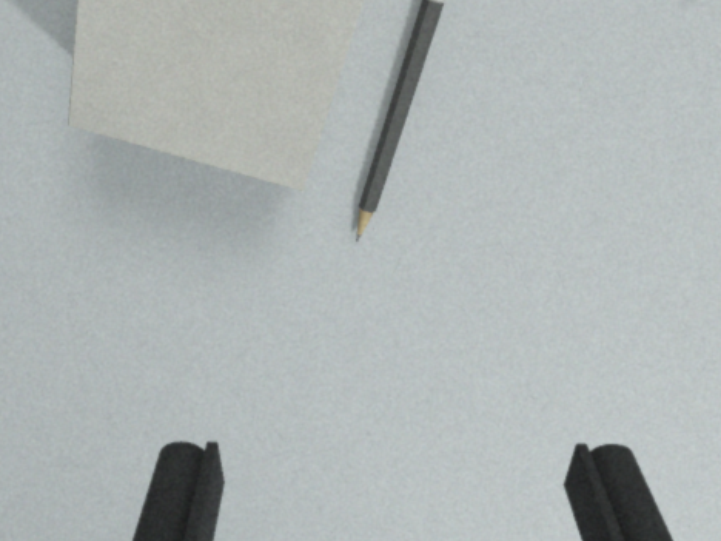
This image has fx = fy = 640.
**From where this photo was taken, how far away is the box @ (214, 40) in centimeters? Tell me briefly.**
Roughly 26 centimetres.

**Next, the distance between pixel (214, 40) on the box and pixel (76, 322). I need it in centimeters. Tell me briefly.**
Straight line: 23 centimetres.

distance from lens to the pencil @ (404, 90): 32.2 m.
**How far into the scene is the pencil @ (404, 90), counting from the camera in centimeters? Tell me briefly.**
That 32.2 m doesn't fit this picture. I'd estimate 32.2 centimetres.

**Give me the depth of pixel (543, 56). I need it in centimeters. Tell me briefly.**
Pixel (543, 56) sits about 32.5 centimetres away.

